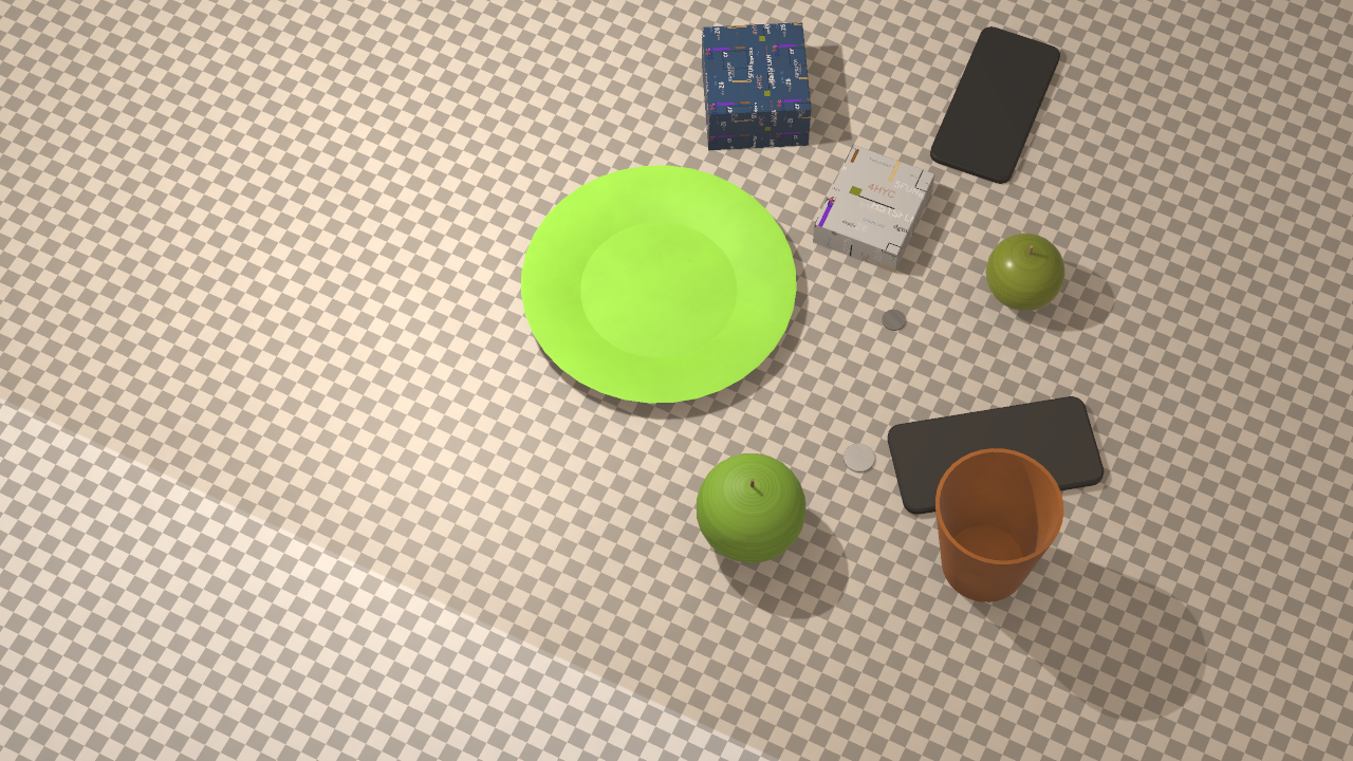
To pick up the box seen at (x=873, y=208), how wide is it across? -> 7 centimetres.
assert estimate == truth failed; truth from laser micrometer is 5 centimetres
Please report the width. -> 5 centimetres.
